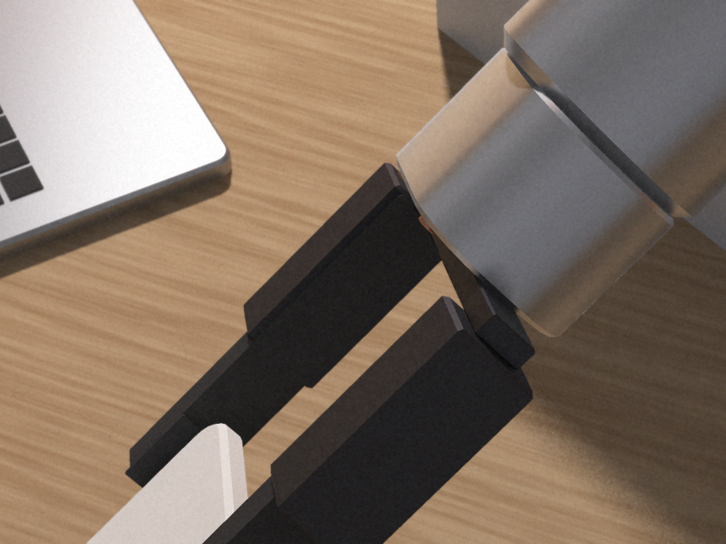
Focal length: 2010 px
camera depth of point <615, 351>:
846 millimeters.
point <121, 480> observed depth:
817 millimeters.
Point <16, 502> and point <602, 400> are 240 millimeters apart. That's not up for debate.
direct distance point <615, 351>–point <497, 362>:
444 millimeters.
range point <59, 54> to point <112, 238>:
116 millimeters.
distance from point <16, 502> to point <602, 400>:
240 millimeters.
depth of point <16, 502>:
803 millimeters.
